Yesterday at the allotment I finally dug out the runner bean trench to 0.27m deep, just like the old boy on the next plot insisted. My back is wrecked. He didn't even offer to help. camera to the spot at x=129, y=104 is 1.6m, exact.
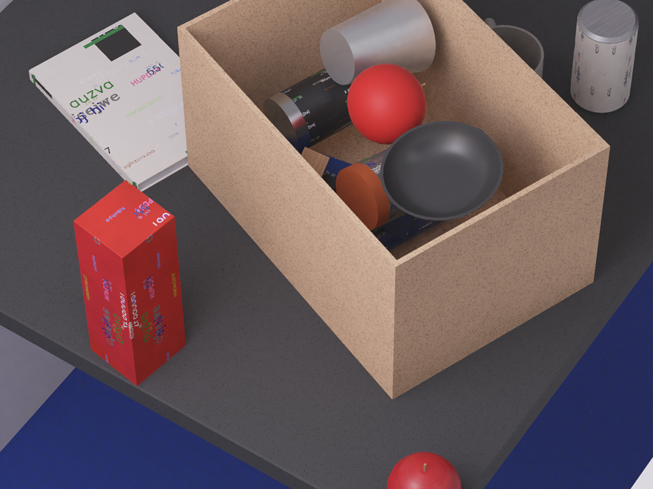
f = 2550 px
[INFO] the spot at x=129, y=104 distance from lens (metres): 1.6
